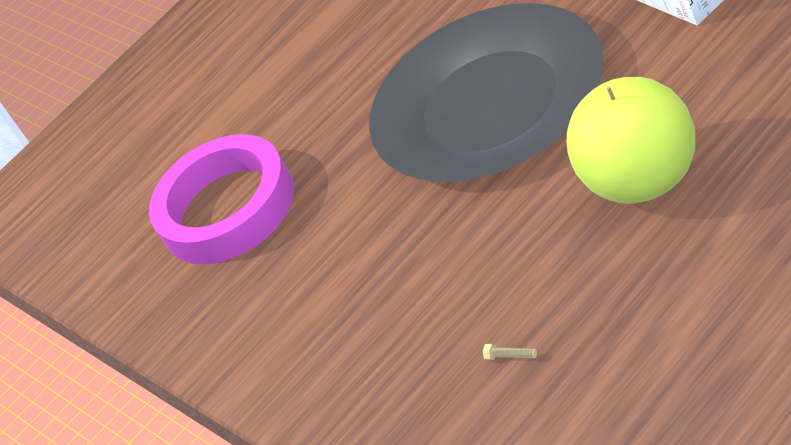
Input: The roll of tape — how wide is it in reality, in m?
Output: 0.1 m
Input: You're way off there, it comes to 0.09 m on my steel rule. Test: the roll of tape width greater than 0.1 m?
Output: no
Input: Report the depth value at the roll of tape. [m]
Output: 1.23 m
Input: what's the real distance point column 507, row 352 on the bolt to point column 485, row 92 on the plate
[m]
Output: 0.22 m
